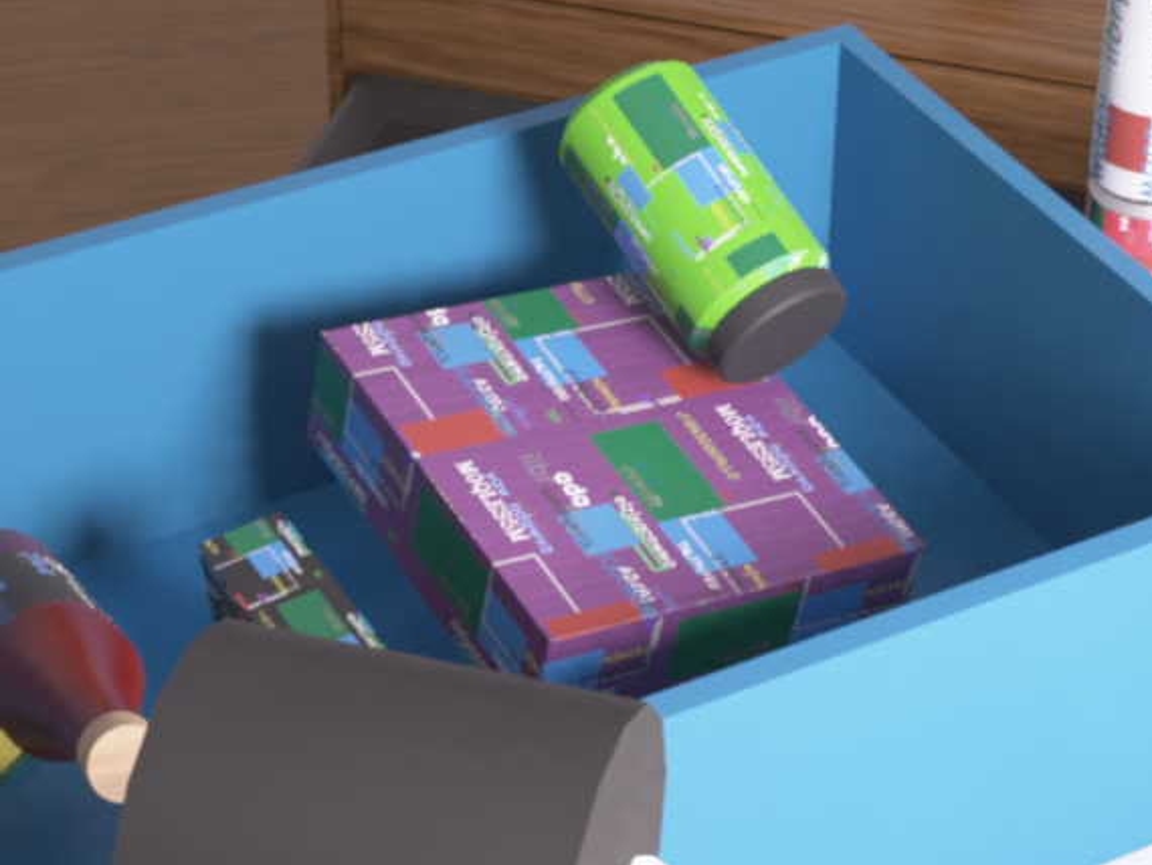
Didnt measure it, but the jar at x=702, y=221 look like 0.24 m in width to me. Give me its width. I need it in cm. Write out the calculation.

Depth ≈ 148.3 cm
Edge pixels: (635, 267), (767, 173)
Span in pixels = sqrt((767 - 635)^2 + (267 - 173)^2) = 162 px
Focal length ≈ 3410 px
True span = depth * span in pixels / focal length = 148.3 * 162 / 3410 = 7.0 cm
